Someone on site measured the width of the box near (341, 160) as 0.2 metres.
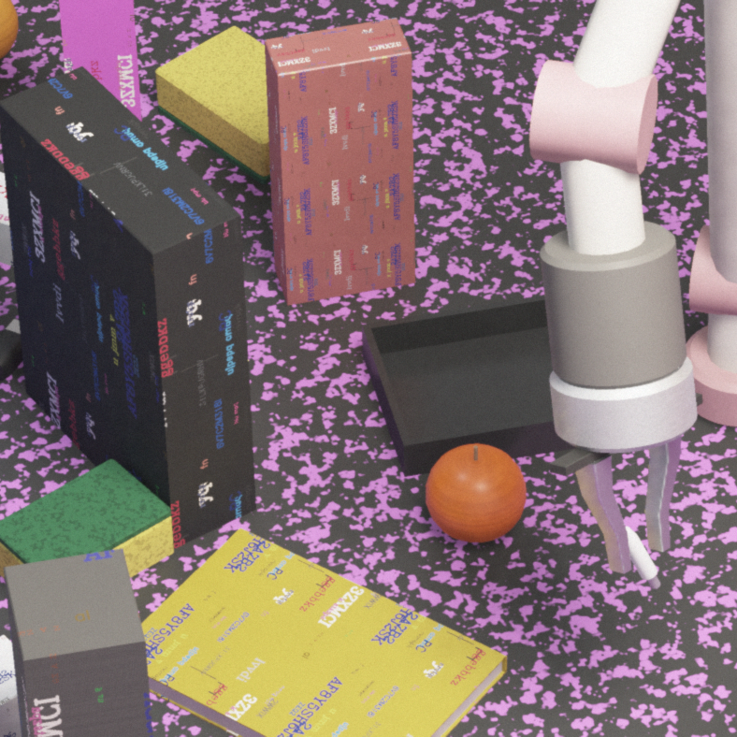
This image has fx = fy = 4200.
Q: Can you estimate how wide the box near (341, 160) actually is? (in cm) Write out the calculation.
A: True span = 20.0 cm (your figure)
Answer: 20.0 cm
